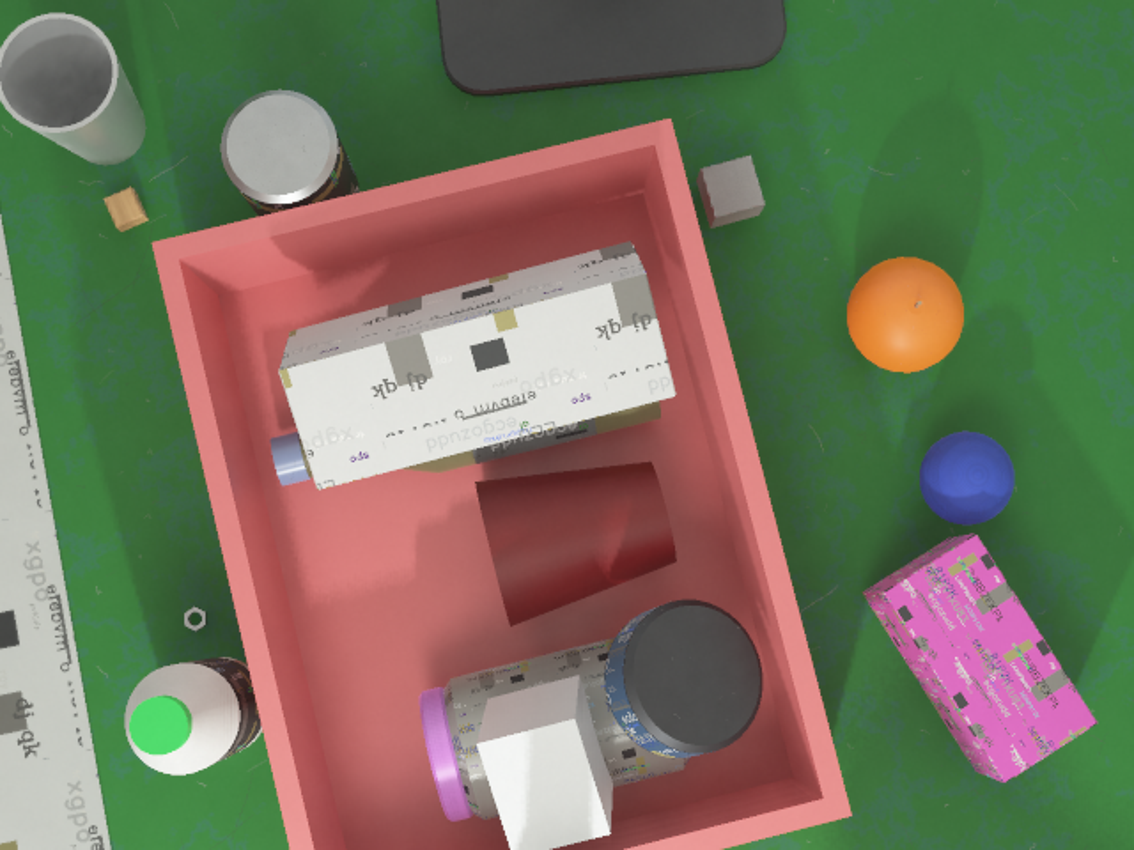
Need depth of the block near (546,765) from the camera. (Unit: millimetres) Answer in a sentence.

It's about 926 mm away.

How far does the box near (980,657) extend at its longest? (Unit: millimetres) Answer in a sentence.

It comes to about 134 mm.

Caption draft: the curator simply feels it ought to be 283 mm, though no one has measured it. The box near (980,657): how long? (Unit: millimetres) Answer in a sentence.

It measures roughly 134 mm.

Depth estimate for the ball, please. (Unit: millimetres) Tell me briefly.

1030 mm from the camera.

